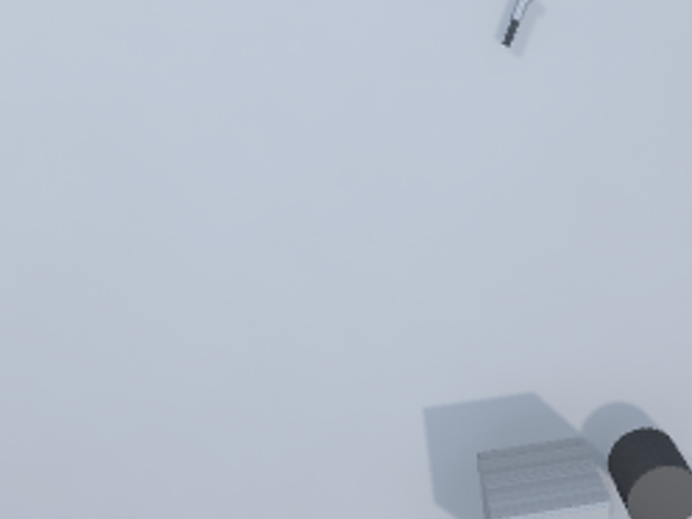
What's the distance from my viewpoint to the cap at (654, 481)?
29.9cm
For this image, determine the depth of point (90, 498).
33.7cm
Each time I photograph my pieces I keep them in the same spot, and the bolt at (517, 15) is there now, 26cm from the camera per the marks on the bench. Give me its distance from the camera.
26cm
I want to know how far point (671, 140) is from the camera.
27.8cm
